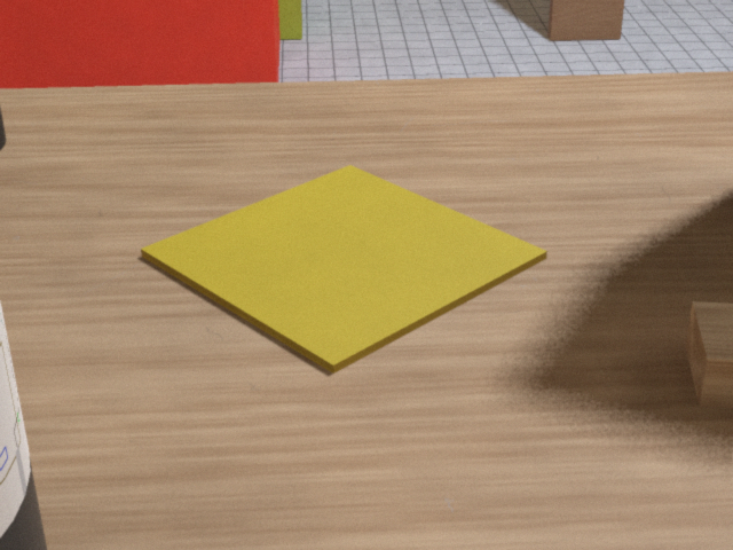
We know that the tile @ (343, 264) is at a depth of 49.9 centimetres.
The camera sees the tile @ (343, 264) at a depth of 49.9 centimetres.
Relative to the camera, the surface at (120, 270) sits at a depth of 50.3 centimetres.
